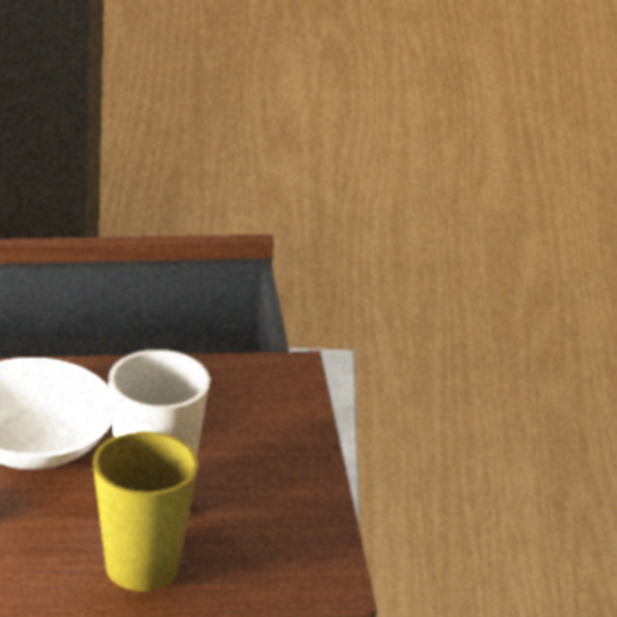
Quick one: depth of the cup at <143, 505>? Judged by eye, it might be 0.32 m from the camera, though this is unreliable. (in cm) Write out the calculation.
Real size ≈ 11.1 cm
Endpoints: (145, 431), (145, 590)
Apparent size = 590 - 431 = 159 px
Focal length ≈ 2810 px
Distance from the camera = focal length * real size / apparent size = 2810 * 11.1 / 159 = 196.2 cm
